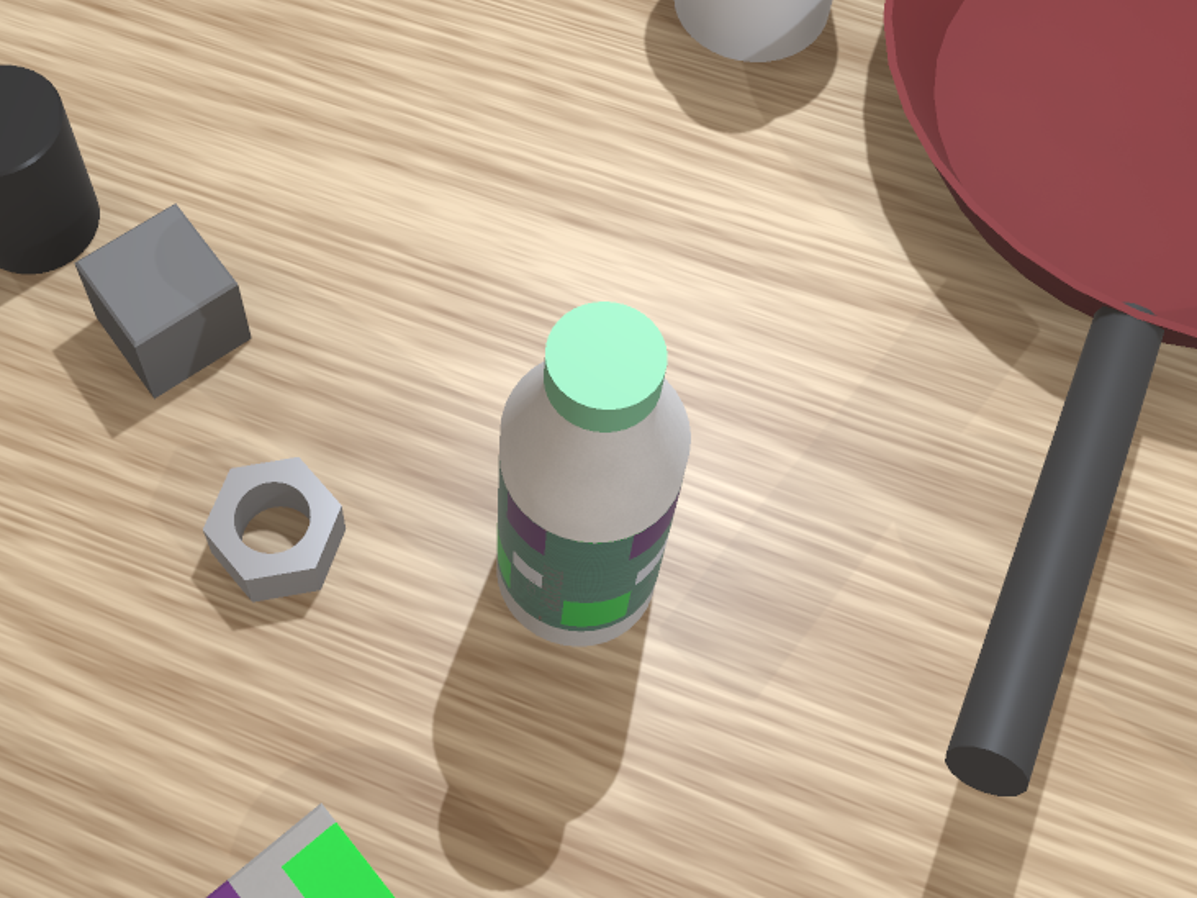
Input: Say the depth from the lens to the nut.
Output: 21.6 inches
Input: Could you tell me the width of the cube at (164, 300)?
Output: 1.7 inches
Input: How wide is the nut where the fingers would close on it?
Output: 1.7 inches
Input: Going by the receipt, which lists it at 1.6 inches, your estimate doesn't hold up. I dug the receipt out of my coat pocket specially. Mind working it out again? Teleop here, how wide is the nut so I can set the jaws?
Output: 1.6 inches
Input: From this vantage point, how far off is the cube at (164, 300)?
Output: 20.7 inches
